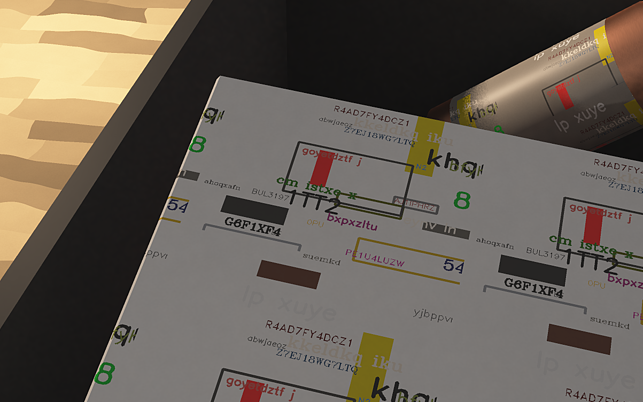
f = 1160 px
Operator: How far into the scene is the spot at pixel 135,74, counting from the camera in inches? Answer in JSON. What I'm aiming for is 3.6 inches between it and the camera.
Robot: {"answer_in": 31.7}
